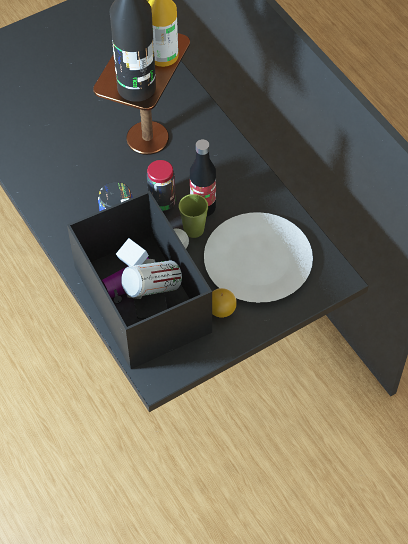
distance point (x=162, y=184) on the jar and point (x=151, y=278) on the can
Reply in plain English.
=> Roughly 0.31m.
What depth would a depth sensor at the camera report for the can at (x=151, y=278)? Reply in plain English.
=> Somewhere near 2.37m.
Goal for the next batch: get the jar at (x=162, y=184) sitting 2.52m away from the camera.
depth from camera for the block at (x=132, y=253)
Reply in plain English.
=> It's roughly 2.43m from the lens.
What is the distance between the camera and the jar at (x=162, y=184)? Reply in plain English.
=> I'd estimate 2.59m.
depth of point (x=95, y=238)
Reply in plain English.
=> Point (x=95, y=238) sits about 2.53m away.
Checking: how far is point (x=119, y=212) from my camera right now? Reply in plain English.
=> That's 2.5m.
